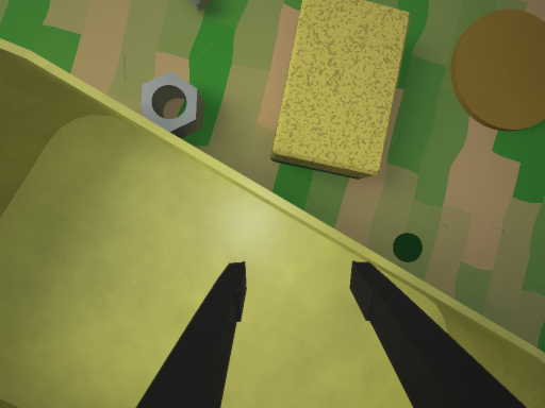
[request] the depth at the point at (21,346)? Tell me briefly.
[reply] The camera depth at the point at (21,346) is 5.7 in.
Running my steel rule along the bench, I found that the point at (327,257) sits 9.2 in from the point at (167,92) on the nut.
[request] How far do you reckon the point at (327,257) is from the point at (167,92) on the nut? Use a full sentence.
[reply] The distance from the point at (167,92) on the nut to the point at (327,257) is 9.2 in.
